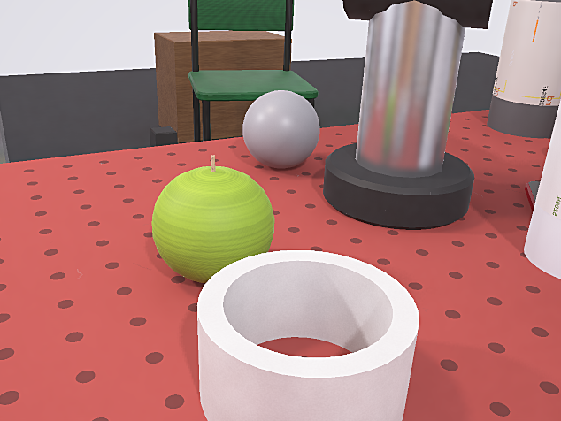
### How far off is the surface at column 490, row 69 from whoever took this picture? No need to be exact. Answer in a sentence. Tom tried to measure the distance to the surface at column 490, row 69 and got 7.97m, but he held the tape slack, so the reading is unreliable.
Relative to the camera, the surface at column 490, row 69 sits at a depth of 5.26m.

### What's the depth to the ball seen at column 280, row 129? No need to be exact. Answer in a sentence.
The z-distance from the camera to the ball seen at column 280, row 129 is 0.5m.

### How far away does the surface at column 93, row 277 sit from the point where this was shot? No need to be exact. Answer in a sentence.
The surface at column 93, row 277 sits 0.35m from the camera.

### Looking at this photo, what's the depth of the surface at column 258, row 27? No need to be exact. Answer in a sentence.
Along the camera's viewing axis, the surface at column 258, row 27 is 2.24m out.

